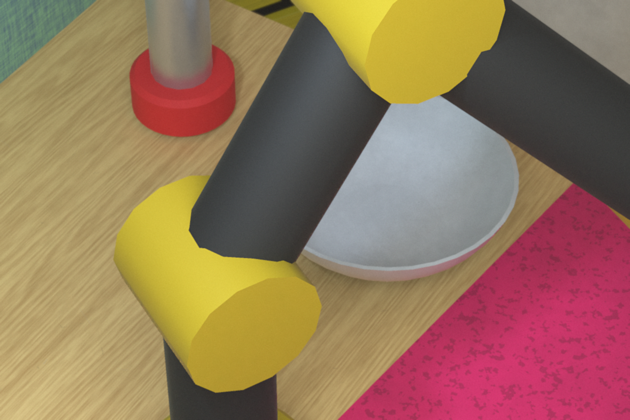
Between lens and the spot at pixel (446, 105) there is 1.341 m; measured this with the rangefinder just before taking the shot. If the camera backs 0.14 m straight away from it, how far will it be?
1.481 m.

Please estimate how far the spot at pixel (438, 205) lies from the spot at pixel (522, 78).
0.371 m.

